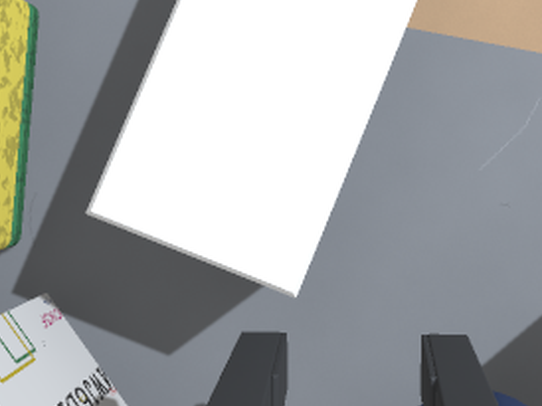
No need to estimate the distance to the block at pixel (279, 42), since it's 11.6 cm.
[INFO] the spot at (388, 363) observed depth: 16.9 cm
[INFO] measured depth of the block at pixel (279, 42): 11.6 cm
